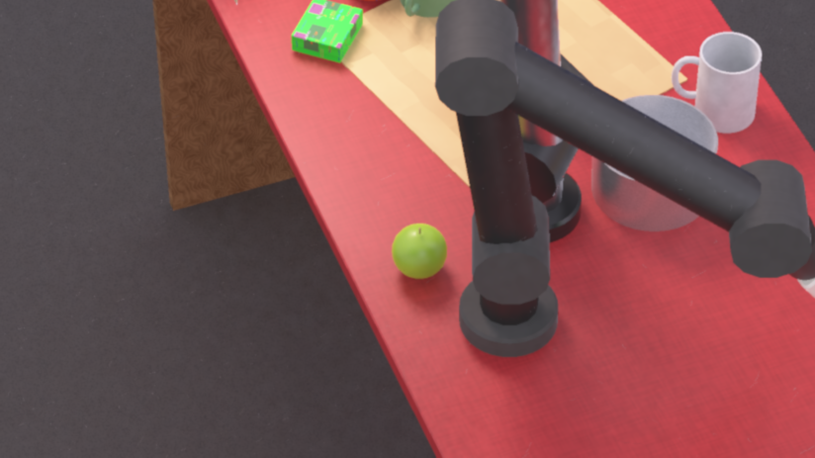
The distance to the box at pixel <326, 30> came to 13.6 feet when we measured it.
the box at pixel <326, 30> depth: 13.6 feet
